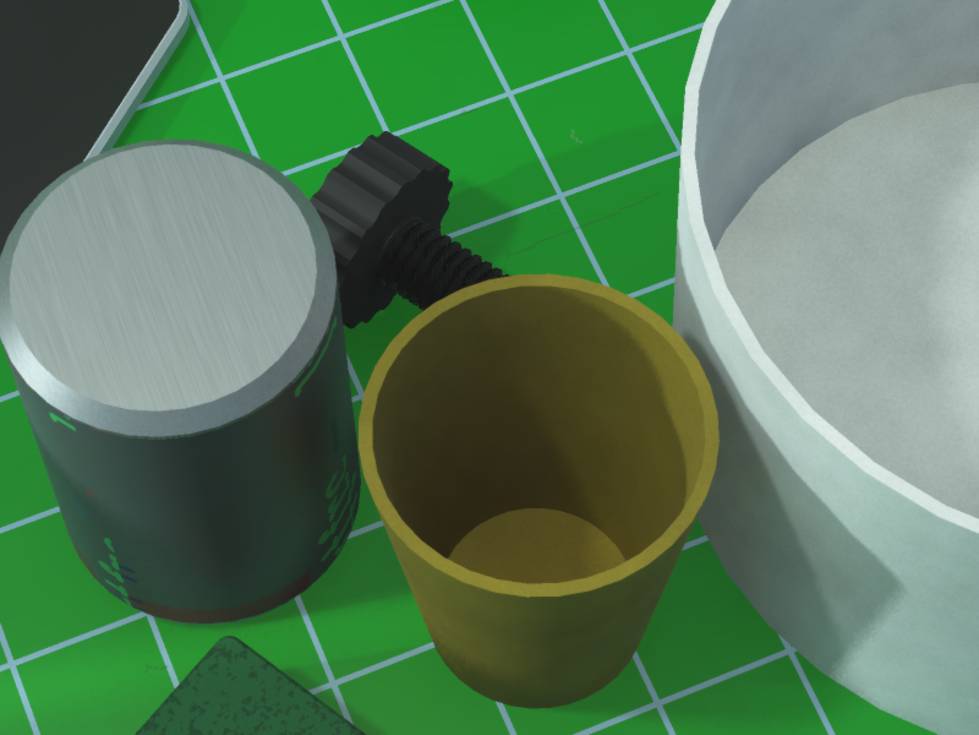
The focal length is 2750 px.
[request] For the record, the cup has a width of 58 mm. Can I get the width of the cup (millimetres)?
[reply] 58 mm.
